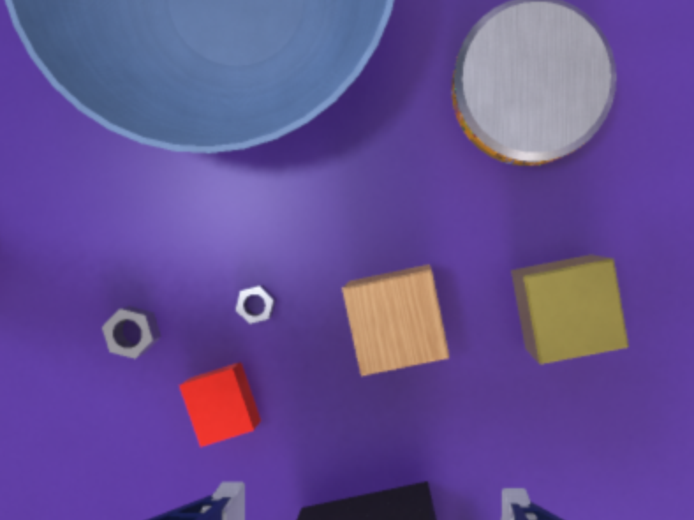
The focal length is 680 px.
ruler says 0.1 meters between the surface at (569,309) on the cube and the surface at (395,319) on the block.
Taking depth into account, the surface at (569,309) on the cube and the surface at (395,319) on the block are 0.1 meters apart.
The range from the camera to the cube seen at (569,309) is 0.38 meters.
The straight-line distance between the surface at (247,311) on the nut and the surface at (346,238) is 0.08 meters.
